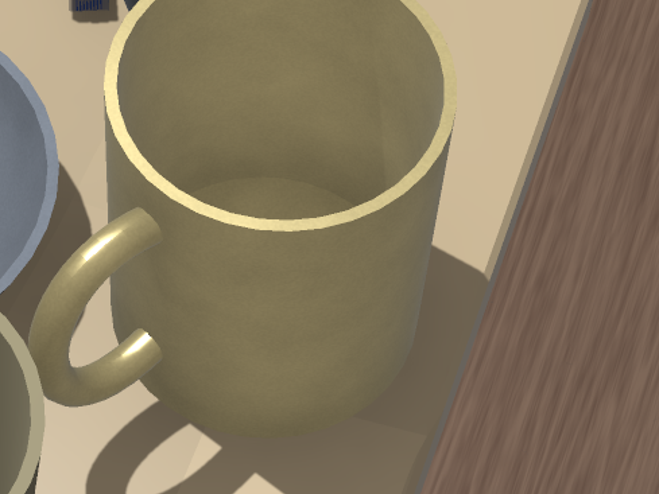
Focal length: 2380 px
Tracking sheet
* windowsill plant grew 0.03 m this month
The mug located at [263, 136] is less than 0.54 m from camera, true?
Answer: No.
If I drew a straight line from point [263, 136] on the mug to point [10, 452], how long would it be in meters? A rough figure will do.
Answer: 0.14 m.
